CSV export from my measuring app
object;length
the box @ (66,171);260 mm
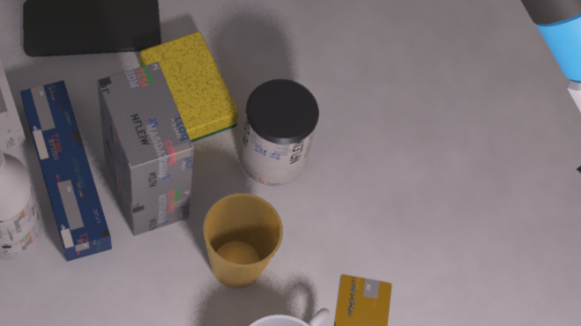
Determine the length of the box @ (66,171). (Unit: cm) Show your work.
Real span ≈ 26.0 cm, as given
No estimate is needed, so the answer is 26.0 cm.
